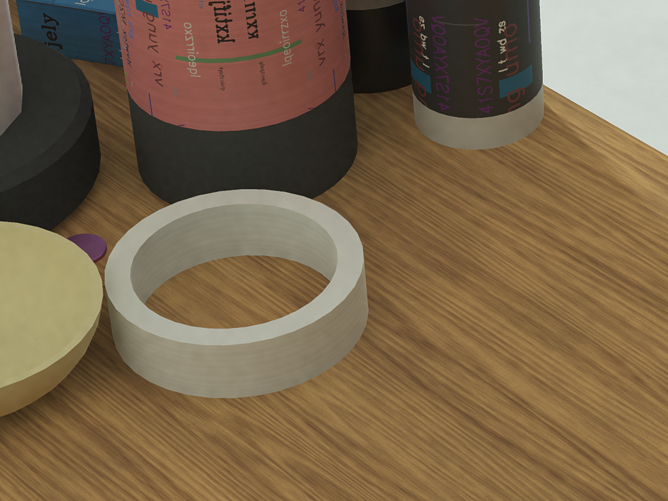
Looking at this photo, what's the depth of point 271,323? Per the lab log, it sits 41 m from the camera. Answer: That 41 m doesn't fit this picture. I'd estimate 41.4 inches.
